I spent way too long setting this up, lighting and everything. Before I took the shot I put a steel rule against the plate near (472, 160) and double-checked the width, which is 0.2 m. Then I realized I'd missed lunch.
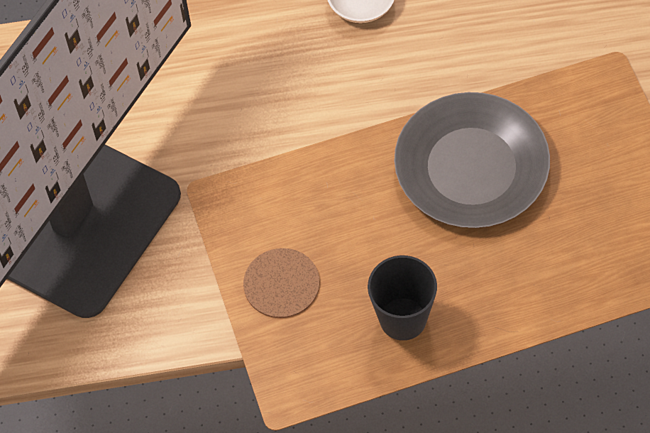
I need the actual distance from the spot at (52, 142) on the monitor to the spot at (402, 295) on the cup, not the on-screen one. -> 0.48 m
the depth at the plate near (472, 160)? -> 2.48 m
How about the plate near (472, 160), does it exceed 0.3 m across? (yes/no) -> No
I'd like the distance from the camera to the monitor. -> 2.24 m
